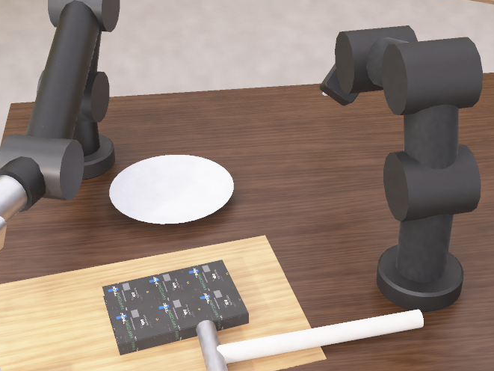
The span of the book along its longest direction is 7.1in.
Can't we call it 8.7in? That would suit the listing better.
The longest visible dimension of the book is 7.1in.
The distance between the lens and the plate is 57.3in.
